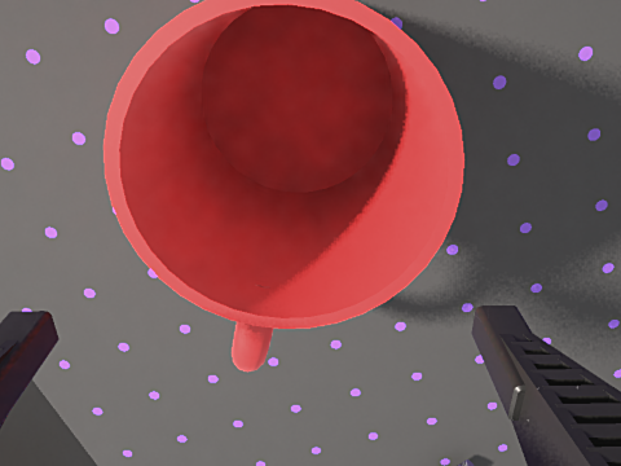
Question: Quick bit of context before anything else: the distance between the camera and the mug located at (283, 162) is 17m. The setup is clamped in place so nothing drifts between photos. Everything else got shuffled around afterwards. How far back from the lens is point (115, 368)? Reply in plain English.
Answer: It's 0.232m away.

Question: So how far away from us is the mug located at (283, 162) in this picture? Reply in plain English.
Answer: It looks closer to 0.185m, so I'd double-check that 17m.

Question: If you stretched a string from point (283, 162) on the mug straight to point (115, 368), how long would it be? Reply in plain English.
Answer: Looks like 0.126m.

